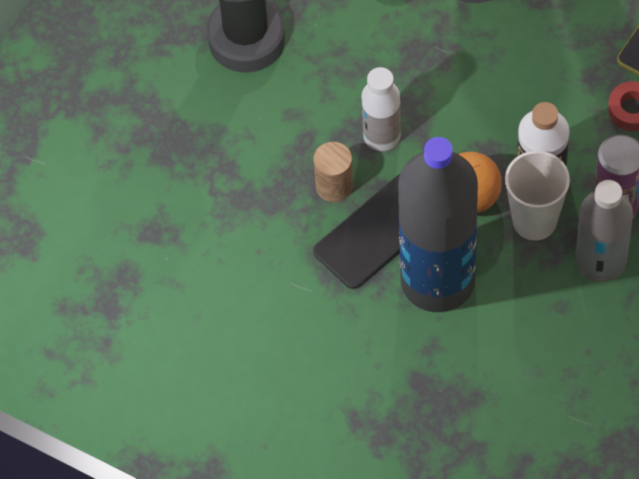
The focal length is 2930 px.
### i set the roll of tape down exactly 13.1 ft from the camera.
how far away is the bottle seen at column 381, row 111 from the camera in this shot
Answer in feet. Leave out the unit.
12.7

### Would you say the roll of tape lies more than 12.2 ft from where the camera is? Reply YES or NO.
YES

